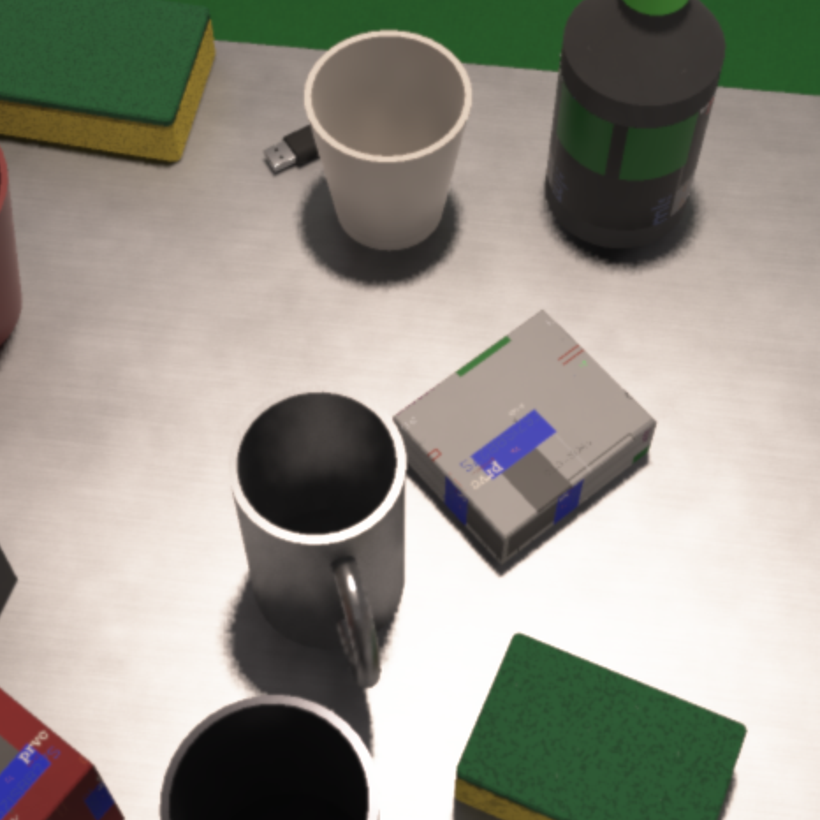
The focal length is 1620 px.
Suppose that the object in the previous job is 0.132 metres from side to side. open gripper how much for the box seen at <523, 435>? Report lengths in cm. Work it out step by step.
Depth ≈ 70.1 cm
Edge pixels: (438, 497), (604, 369)
Size in the image = √((604 − 438)² + (497 − 369)²) = 210 px
Physical size = depth × size in the image ÷ focal length = 70.1 × 210 ÷ 1620 = 9.1 cm
